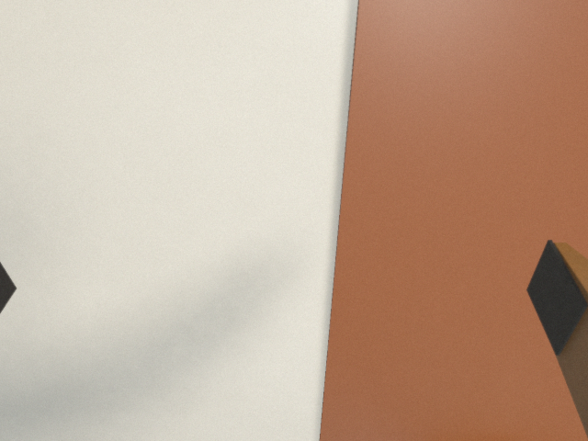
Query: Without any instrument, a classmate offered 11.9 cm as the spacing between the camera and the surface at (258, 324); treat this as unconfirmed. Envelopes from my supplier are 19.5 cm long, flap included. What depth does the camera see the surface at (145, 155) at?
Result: about 13.8 cm
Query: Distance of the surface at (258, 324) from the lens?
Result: about 19.3 cm
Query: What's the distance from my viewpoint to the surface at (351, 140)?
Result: about 13 cm
